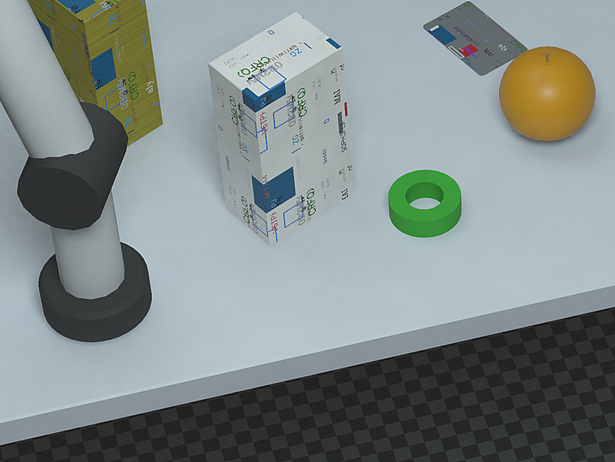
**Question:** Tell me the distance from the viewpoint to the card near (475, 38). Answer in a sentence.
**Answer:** The z-distance from the camera to the card near (475, 38) is 2.42 m.

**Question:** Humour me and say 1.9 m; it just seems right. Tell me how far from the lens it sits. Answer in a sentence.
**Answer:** The distance from the camera to the card near (475, 38) is 2.42 m.

